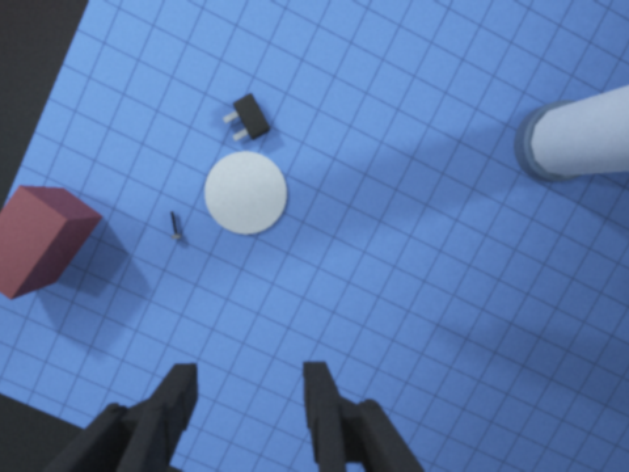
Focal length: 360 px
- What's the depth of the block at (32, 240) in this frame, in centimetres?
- 31.9 cm
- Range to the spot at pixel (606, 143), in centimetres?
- 34.1 cm
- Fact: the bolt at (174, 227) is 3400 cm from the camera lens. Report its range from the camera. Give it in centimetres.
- I think there's been a mix-up: it looks like 39.8 cm, not 3400 cm.
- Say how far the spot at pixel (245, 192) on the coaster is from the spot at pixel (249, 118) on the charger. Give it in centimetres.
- 8.1 cm
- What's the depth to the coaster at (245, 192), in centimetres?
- 40.9 cm
